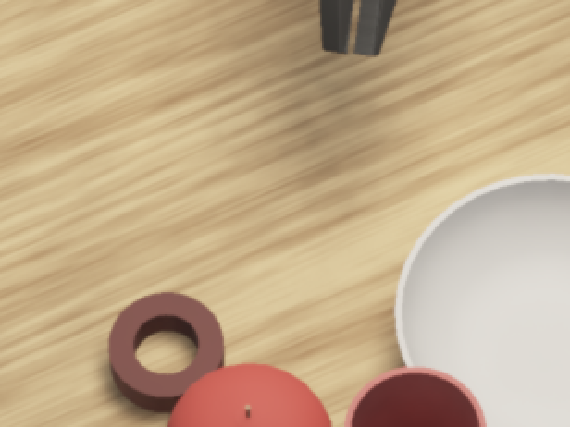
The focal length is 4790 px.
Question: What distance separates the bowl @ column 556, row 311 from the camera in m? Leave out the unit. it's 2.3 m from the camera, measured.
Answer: 2.3

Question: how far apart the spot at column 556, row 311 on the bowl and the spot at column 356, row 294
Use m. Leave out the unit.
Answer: 0.1

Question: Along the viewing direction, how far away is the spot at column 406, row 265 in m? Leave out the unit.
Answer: 2.27

